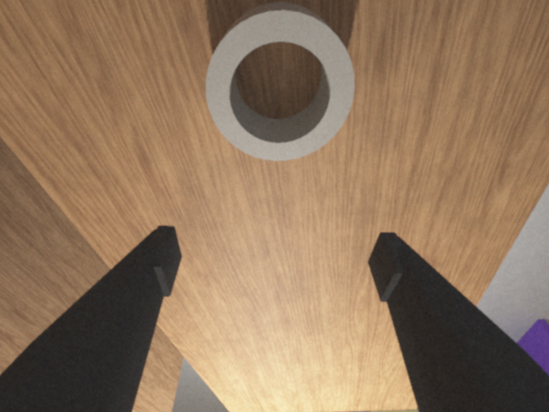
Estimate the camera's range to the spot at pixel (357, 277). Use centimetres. 44.6
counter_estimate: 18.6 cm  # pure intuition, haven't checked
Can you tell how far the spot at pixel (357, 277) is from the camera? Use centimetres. 44.6
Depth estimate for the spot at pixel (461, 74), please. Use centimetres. 25
